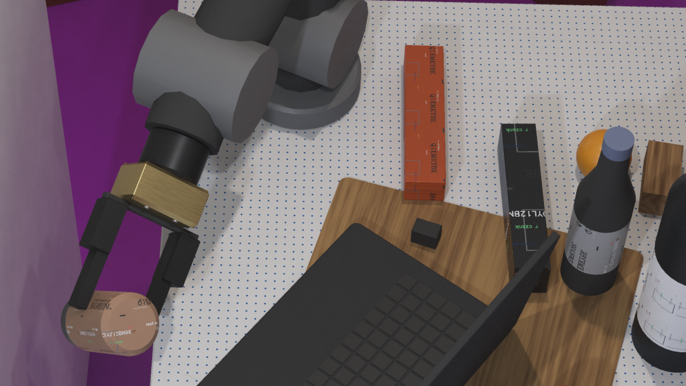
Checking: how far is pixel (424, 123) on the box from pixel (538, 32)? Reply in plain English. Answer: 0.22 m
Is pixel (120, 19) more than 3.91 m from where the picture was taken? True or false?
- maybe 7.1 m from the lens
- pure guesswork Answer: false
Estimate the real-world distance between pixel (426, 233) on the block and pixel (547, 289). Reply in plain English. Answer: Approximately 0.14 m.
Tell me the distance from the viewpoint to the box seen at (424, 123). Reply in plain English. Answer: 2.16 m from the camera.
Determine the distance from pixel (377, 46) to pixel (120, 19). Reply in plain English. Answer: Estimated: 1.11 m.
